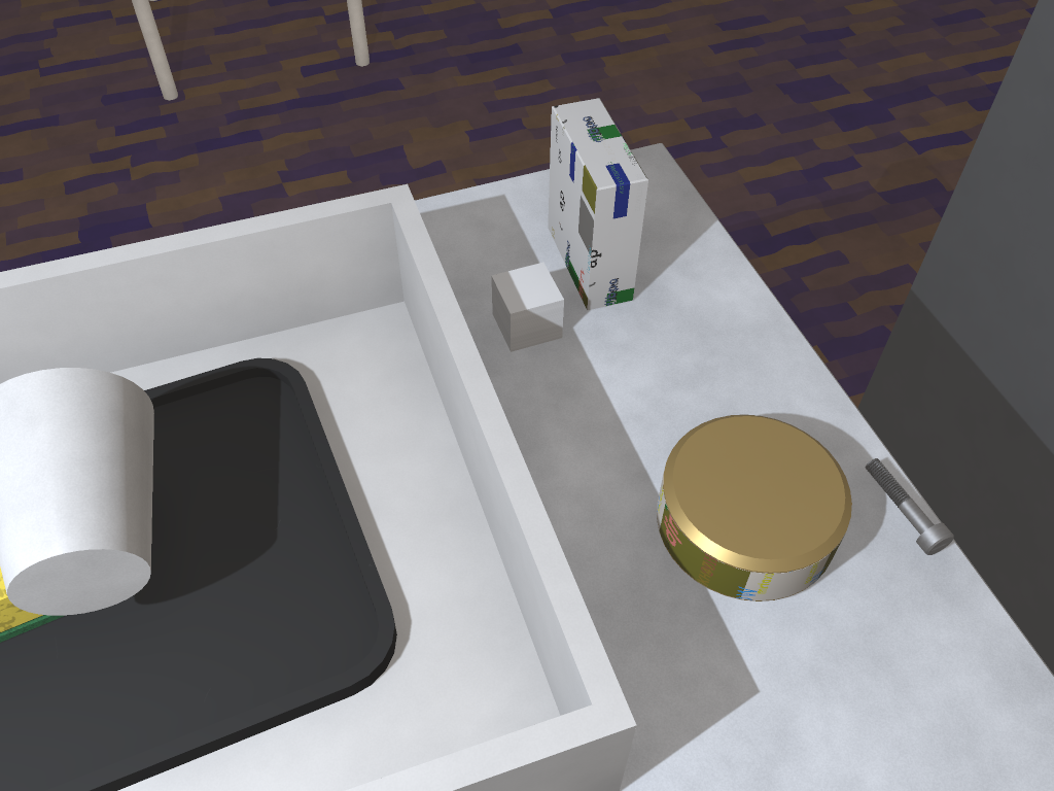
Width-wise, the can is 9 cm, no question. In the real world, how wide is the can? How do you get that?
Real size = 9.0 cm (from the question)
No estimate is needed, so the answer is 9.0 cm.
